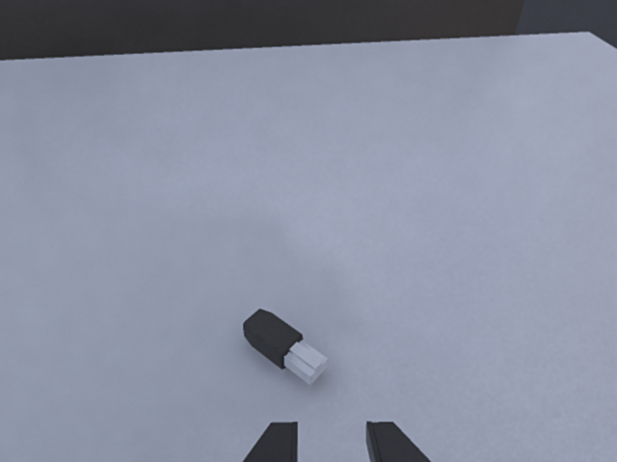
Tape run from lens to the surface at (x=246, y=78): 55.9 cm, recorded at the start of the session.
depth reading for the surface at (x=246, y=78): 55.9 cm.
